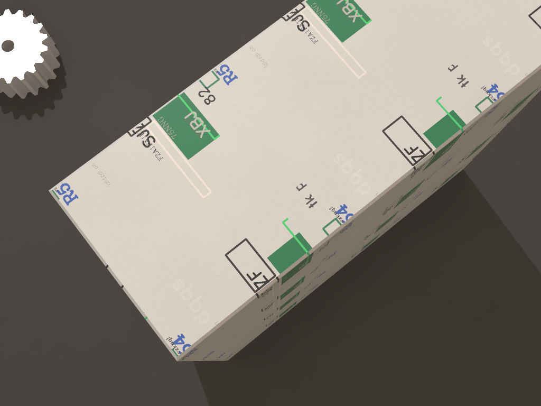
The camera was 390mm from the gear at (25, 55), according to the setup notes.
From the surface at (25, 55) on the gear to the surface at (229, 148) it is 240mm.
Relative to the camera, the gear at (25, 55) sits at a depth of 390mm.
